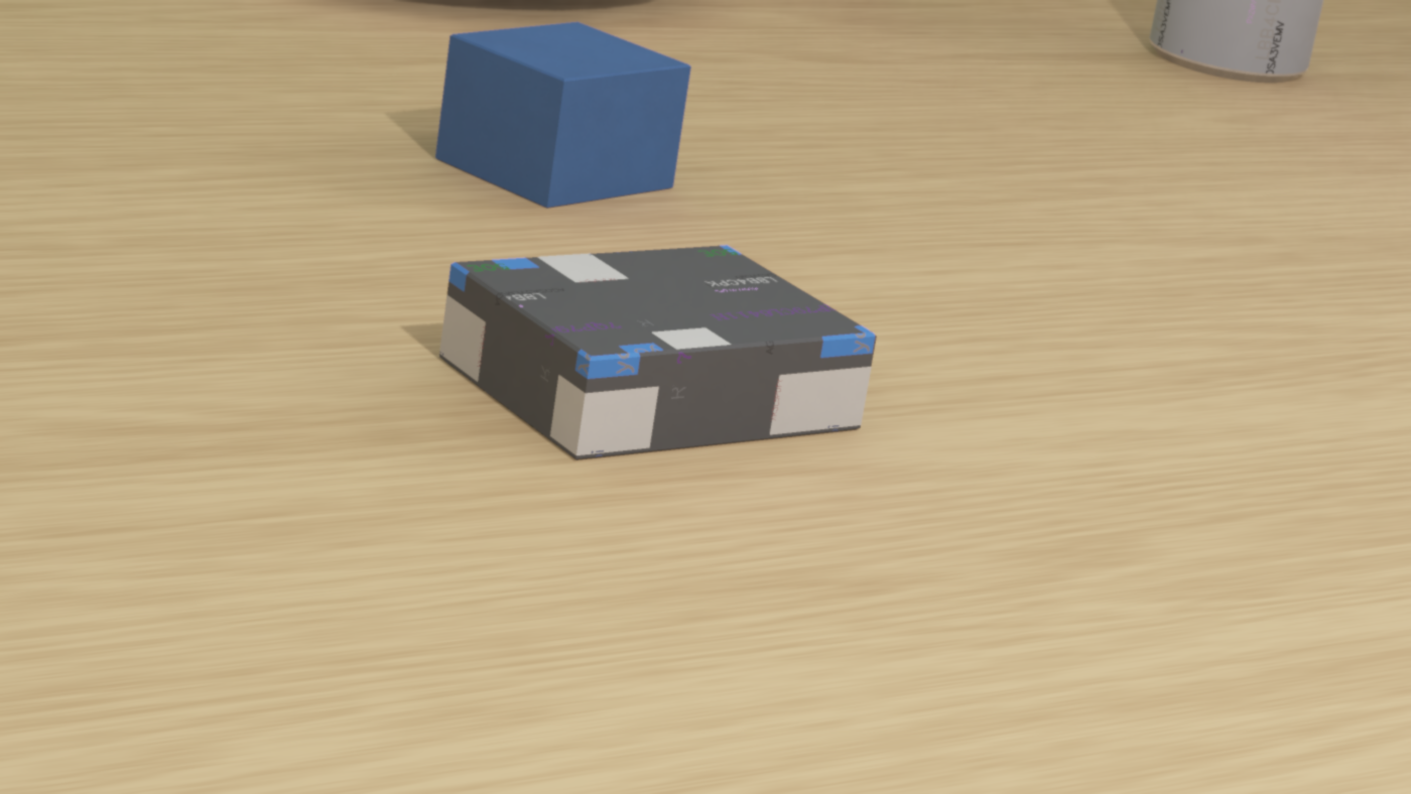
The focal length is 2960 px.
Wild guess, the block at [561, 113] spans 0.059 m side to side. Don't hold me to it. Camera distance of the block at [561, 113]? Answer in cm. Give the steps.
Actual size ≈ 7.5 cm
Edges: (442, 100), (682, 129)
Size in pixels = √((682 − 442)² + (129 − 100)²) = 242 px
Distance from the camera = focal length × actual size ÷ size in pixels = 2960 × 7.5 ÷ 242 = 91.7 cm
